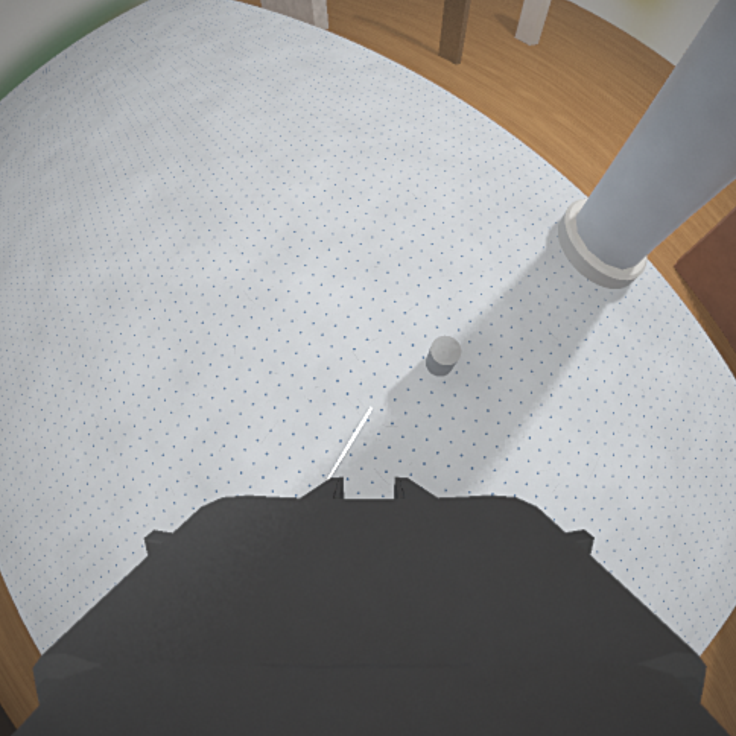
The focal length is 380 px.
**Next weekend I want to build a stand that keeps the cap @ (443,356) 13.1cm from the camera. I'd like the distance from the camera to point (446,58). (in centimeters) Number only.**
167.7

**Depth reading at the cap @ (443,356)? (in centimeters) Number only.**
23.6

